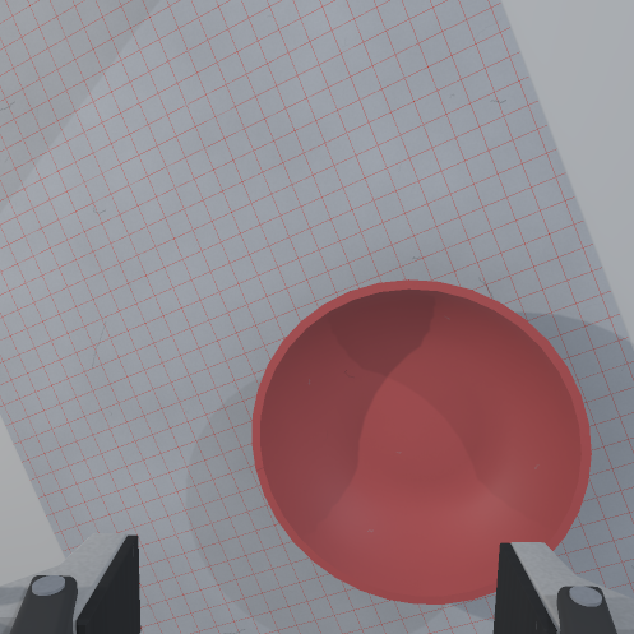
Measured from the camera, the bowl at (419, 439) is 242 millimeters away.
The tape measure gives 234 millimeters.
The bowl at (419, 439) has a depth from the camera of 234 millimeters.
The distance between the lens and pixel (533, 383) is 211 millimeters.
